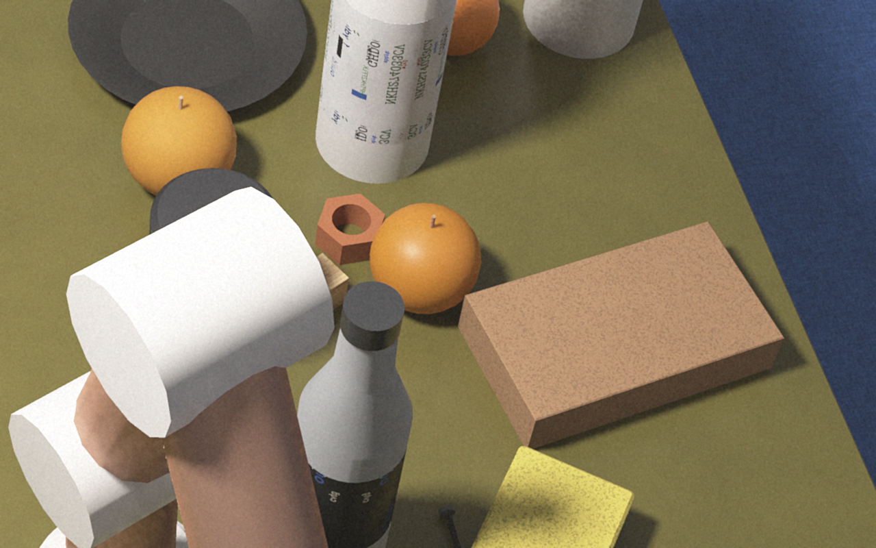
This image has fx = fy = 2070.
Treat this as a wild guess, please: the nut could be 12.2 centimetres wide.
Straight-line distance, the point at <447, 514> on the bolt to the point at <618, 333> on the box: 15.8 centimetres.
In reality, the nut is 3.6 centimetres wide.
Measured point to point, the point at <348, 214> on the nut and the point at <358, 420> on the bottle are 29.7 centimetres apart.
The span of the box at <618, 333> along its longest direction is 17.9 centimetres.
